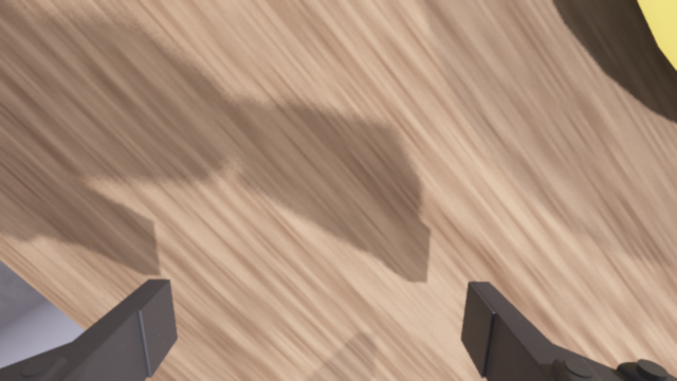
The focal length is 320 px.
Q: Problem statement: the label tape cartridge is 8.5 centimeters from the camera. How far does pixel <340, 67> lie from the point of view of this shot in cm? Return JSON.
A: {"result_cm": 10.7}
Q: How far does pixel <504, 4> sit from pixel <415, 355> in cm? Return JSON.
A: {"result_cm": 13.4}
